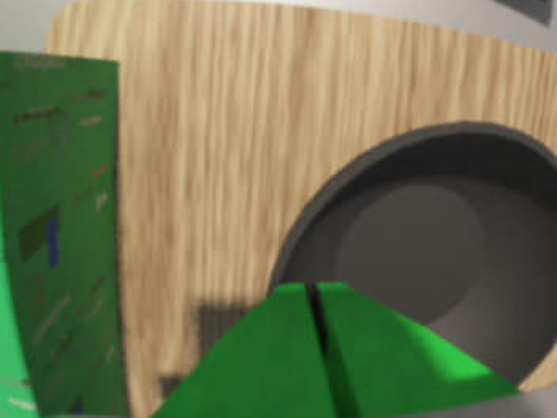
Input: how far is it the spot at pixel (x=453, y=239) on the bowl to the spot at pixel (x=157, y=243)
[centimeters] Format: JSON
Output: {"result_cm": 11.1}
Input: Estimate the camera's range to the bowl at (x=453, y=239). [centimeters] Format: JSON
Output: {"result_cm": 14.8}
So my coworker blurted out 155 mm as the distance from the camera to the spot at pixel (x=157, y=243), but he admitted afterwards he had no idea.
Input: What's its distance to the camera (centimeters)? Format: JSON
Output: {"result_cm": 14.7}
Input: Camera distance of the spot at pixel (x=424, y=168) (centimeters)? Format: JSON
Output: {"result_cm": 13.4}
